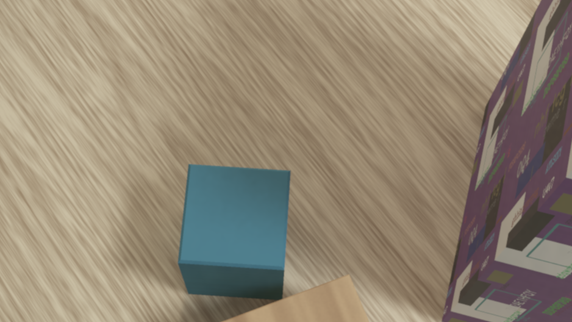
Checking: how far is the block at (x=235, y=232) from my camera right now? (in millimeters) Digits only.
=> 291
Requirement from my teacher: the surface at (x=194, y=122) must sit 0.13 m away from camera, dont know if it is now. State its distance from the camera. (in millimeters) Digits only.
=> 352
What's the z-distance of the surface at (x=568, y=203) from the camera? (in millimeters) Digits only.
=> 202
